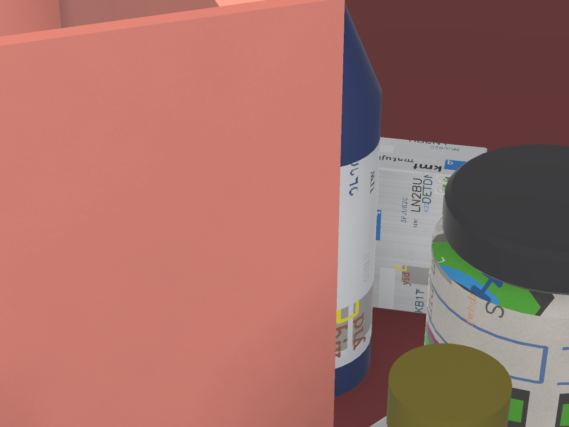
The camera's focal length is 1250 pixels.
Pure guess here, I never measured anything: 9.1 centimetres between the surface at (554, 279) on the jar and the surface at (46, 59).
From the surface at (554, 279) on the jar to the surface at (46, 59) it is 16.7 centimetres.
